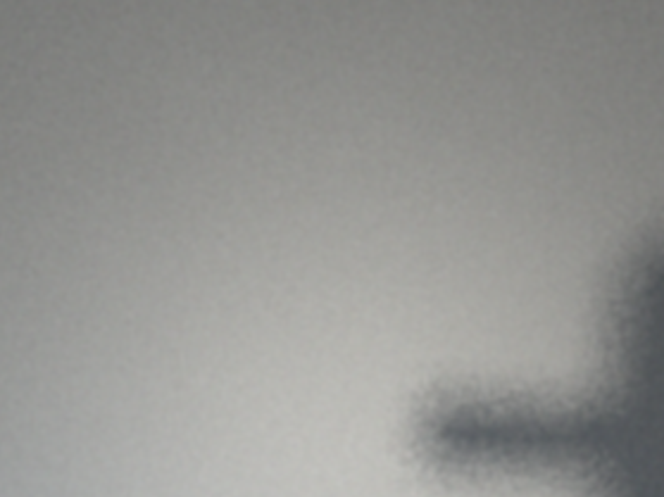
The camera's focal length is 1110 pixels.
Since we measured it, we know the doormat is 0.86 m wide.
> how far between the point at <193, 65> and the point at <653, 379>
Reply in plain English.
About 0.113 m, straight-line.
